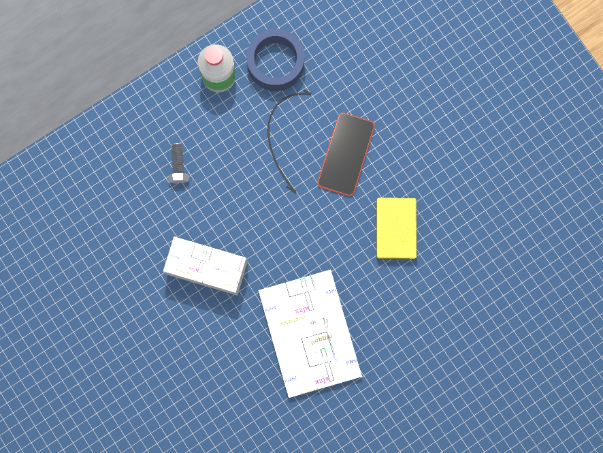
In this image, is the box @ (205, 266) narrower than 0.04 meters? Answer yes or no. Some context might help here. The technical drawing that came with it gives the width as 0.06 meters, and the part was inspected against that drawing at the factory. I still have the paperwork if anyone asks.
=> no
